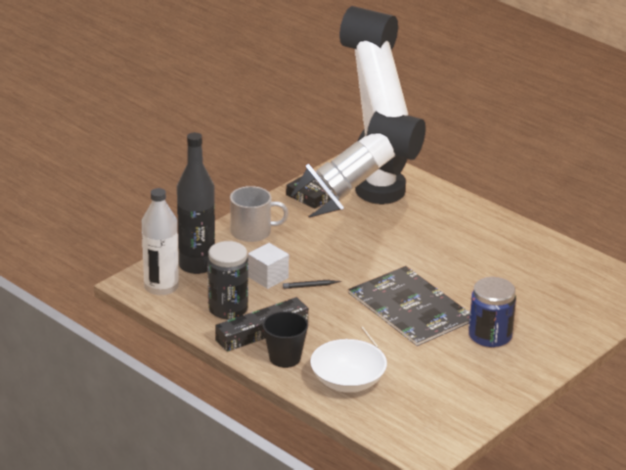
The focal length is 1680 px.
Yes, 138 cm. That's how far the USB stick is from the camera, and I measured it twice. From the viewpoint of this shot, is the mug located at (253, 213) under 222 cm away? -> No
